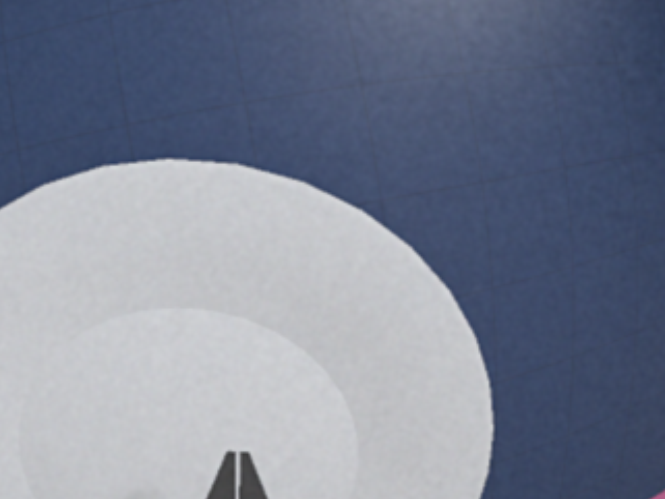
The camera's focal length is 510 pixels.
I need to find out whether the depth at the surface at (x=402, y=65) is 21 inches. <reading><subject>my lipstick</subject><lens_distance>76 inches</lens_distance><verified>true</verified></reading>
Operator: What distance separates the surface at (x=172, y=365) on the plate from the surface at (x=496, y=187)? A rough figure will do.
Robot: 6 inches
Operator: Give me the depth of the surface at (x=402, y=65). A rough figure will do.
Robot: 7 inches
